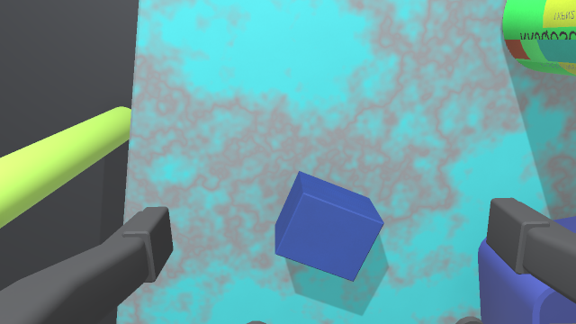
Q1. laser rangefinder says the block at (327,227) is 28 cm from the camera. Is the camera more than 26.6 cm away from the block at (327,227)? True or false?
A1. true

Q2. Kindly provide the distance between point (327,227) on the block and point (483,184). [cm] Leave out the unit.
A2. 14.2

